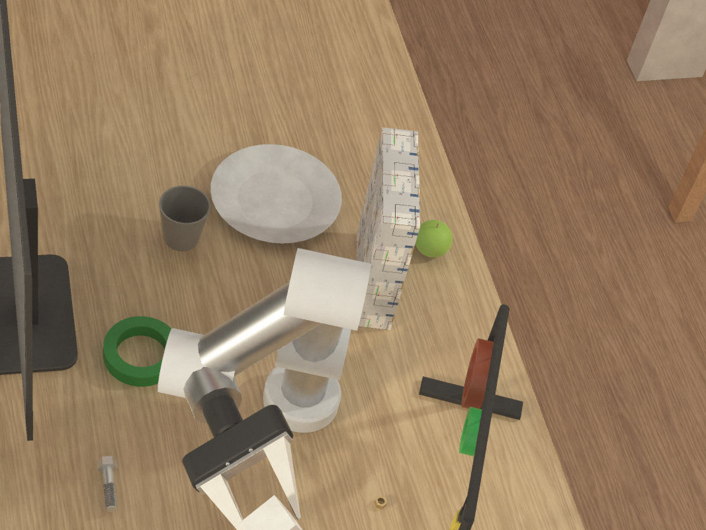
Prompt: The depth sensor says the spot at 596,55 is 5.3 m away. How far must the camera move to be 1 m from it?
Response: That comes to 4.3 m.

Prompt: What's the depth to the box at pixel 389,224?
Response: Depth: 3 m.

